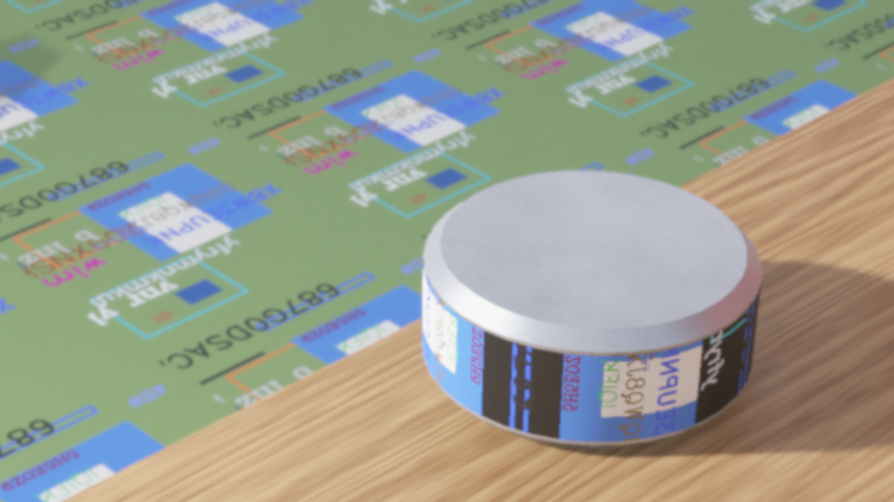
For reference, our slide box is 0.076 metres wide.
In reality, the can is 0.083 metres wide.
